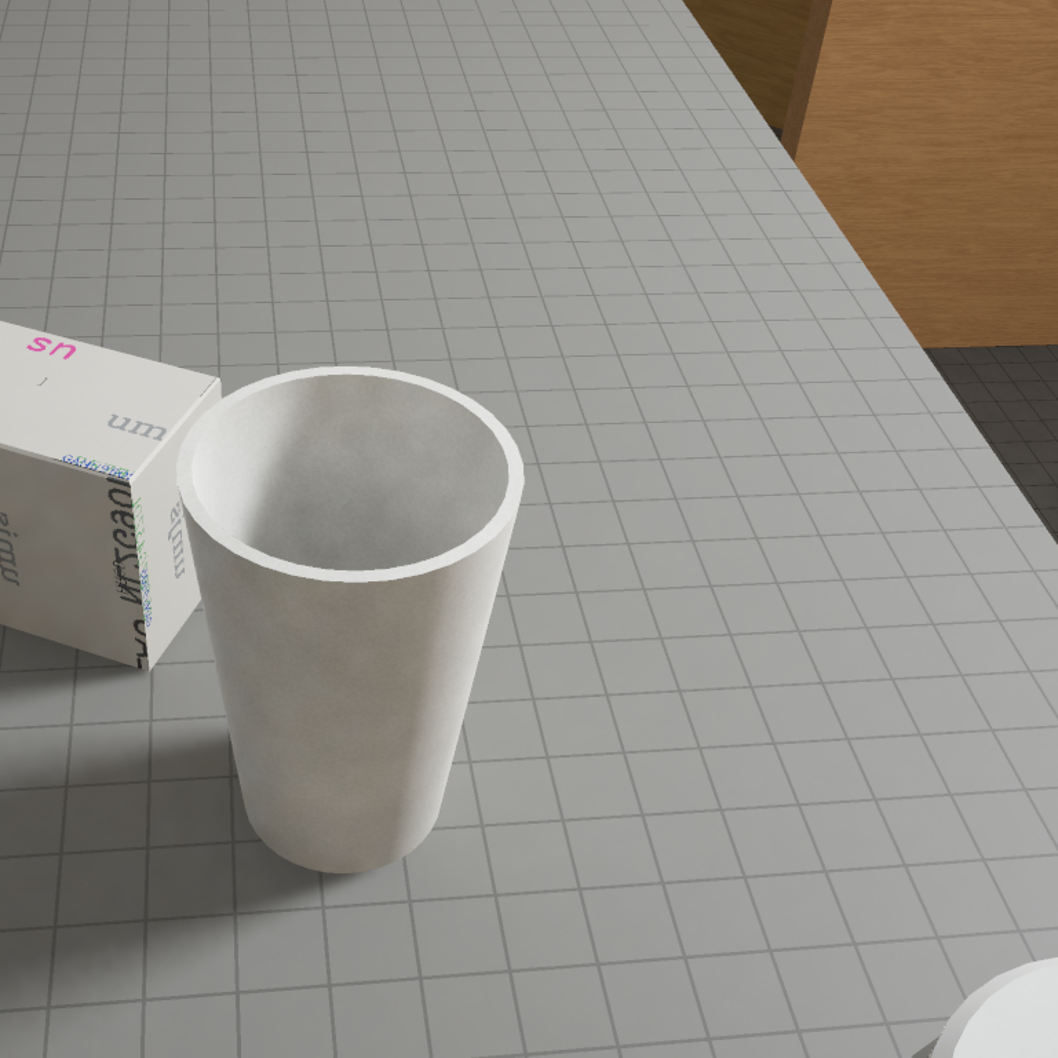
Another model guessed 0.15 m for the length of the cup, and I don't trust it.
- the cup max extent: 0.112 m
